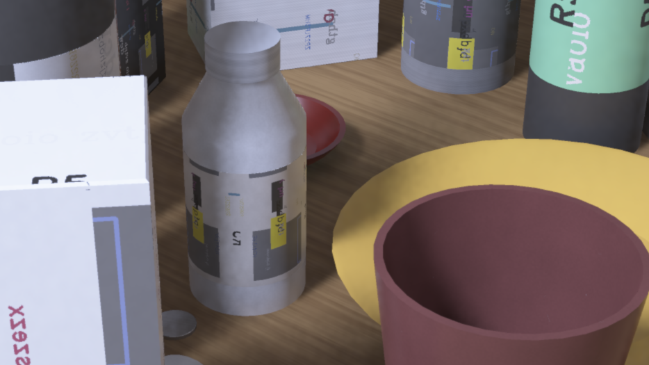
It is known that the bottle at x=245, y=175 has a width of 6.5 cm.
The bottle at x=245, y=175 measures 6.5 cm across.
